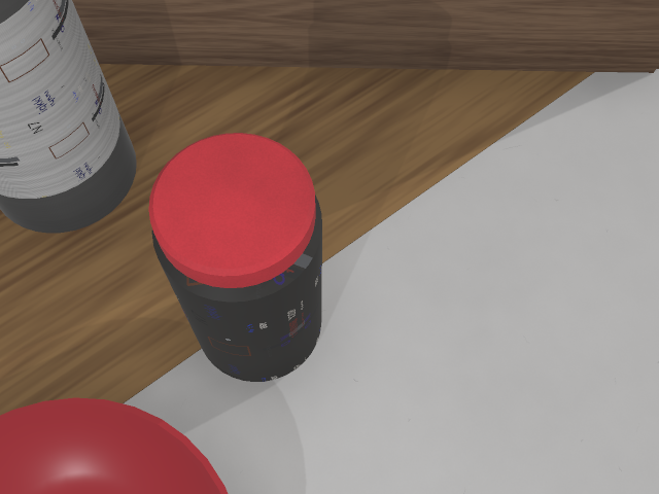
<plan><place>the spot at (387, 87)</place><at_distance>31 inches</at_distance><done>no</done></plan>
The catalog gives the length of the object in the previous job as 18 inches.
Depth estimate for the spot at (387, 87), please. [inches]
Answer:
18 inches
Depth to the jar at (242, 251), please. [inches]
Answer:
10 inches
